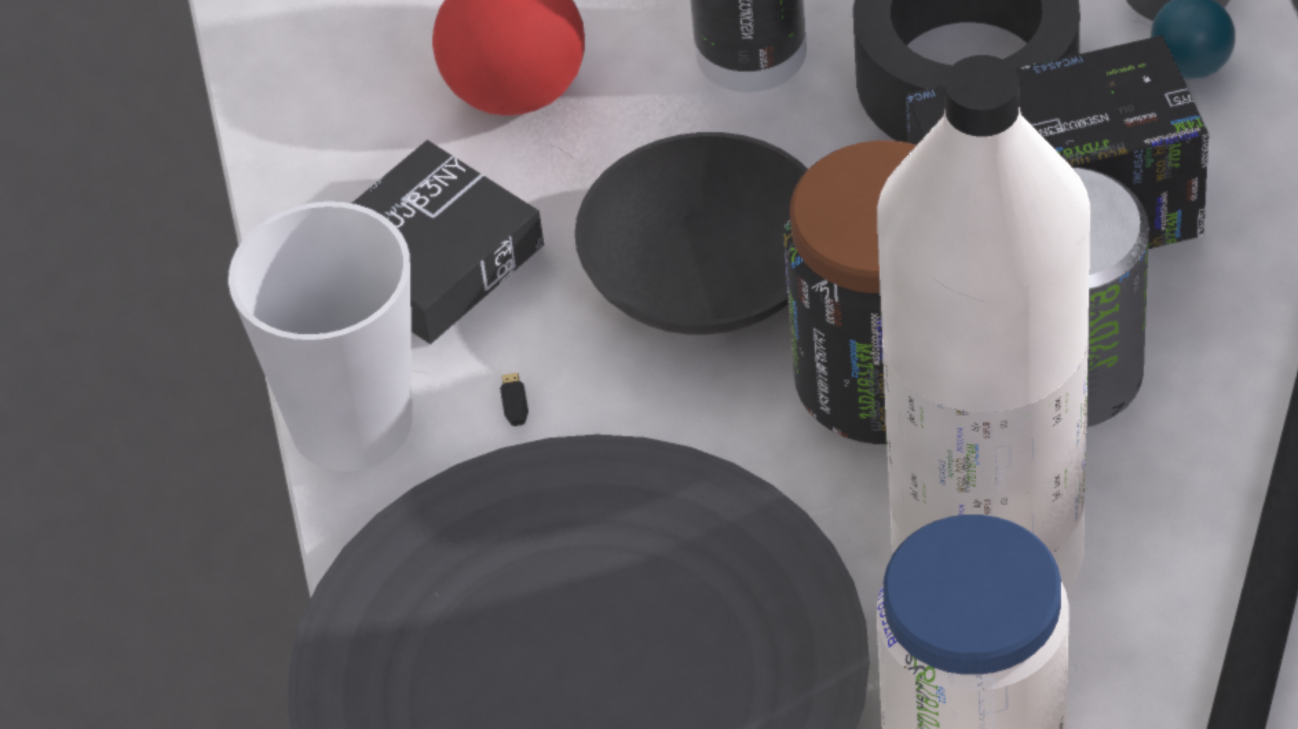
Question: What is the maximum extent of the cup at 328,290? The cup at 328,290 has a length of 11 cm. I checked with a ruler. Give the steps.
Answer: True size ≈ 11.0 cm (as stated)
No estimate is needed, so the answer is 11.0 cm.
